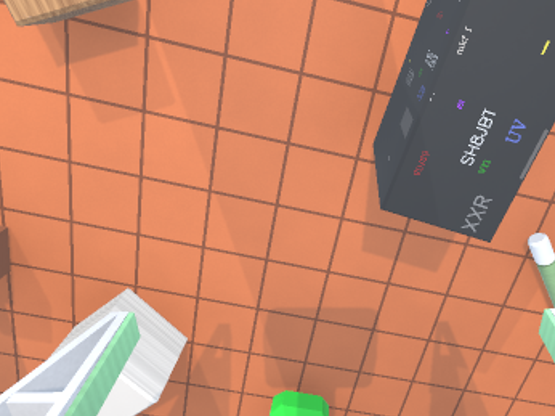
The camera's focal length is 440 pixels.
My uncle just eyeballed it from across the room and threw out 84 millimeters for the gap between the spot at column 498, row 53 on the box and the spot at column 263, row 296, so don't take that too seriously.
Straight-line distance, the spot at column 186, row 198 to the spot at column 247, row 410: 114 millimeters.
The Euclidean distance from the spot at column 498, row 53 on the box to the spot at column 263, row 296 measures 137 millimeters.
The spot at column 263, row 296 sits 192 millimeters from the camera.
